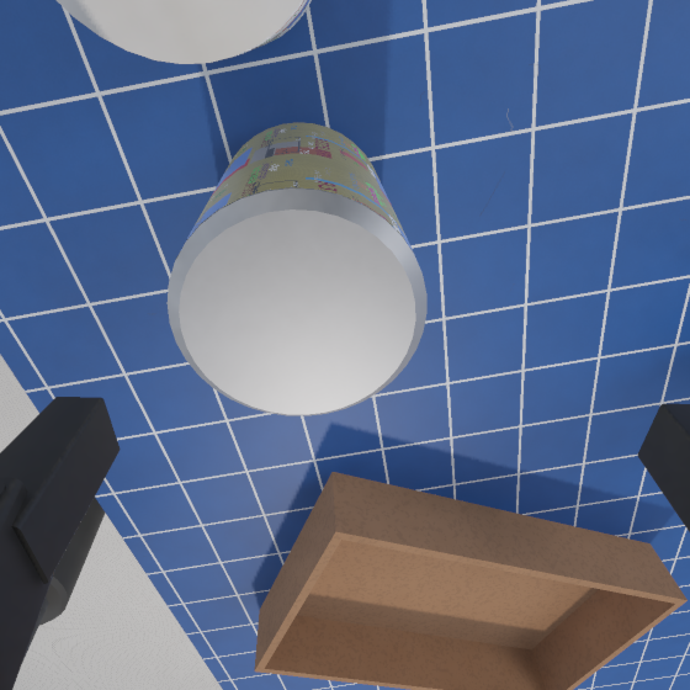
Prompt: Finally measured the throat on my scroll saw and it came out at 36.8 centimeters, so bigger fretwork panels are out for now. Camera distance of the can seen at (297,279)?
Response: It's roughly 13.1 centimeters from the lens.

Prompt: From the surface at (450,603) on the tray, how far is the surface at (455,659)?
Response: Roughly 6.1 centimeters in a straight line.

